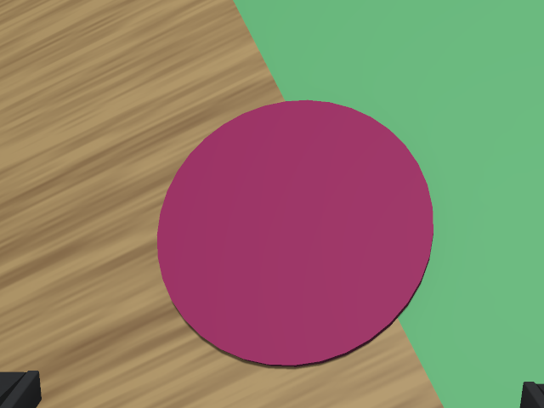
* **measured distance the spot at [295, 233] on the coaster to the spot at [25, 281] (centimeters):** 9.9
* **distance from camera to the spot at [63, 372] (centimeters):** 20.4
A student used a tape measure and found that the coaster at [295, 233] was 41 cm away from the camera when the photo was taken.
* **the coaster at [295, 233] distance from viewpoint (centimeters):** 41
